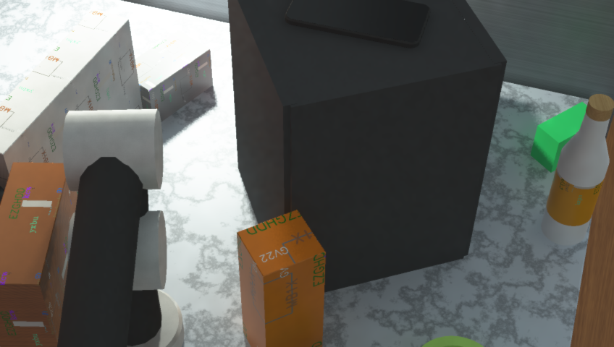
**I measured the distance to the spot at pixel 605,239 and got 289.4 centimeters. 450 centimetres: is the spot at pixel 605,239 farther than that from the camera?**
Nope

